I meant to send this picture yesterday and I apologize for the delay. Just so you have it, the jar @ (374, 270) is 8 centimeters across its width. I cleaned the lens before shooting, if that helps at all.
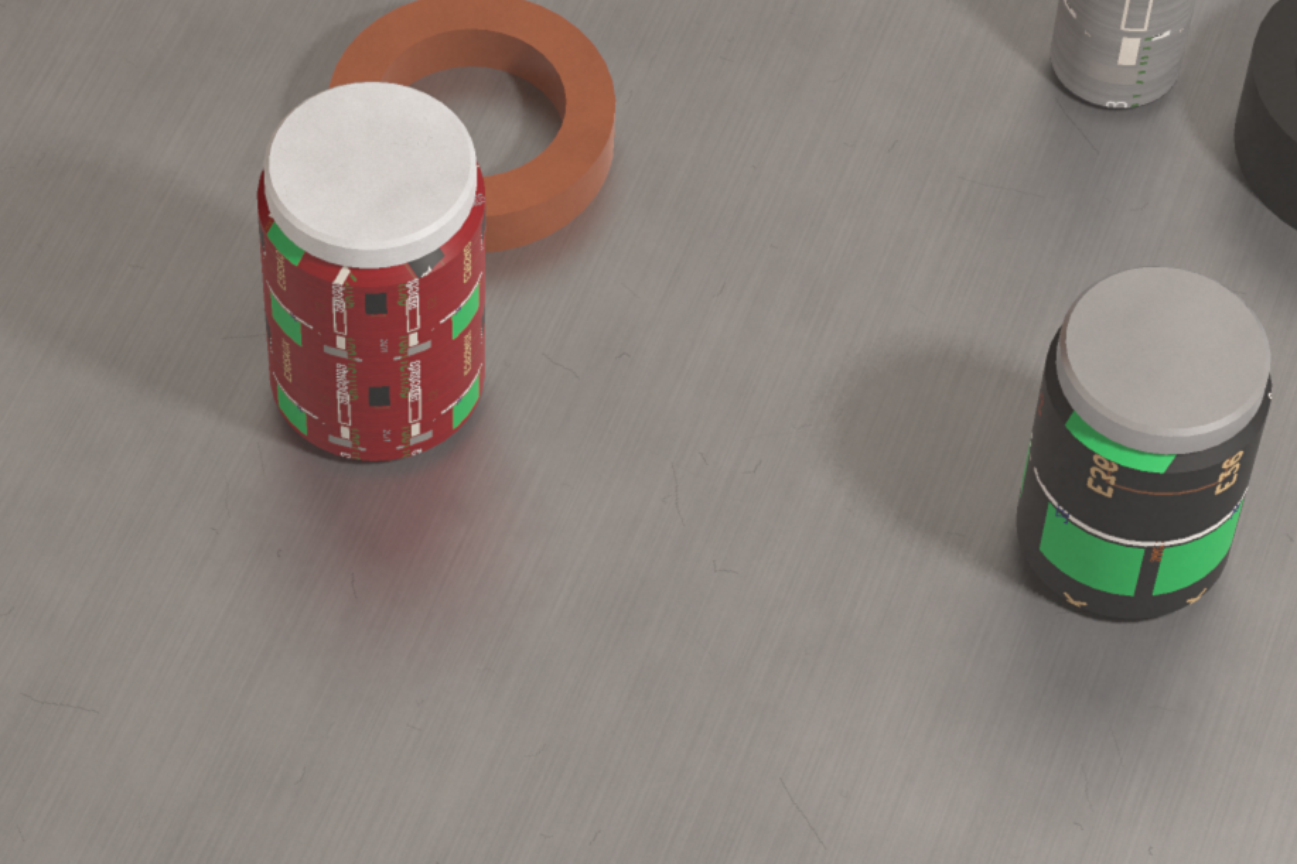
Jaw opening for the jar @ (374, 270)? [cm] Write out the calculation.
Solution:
Physical size ~ 8.0 cm (as stated)
Answer: 8.0 cm
